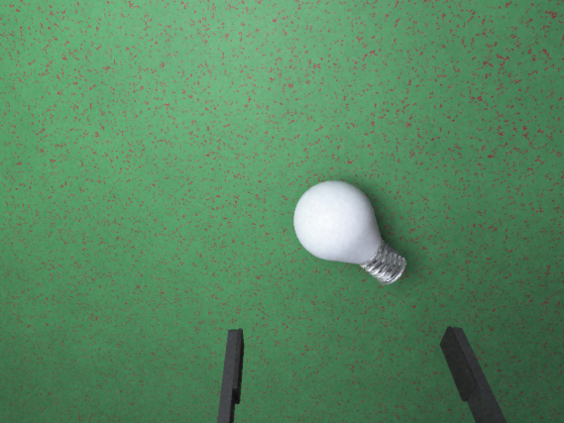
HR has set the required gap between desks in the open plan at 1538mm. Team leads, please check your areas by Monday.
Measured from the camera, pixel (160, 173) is 288mm away.
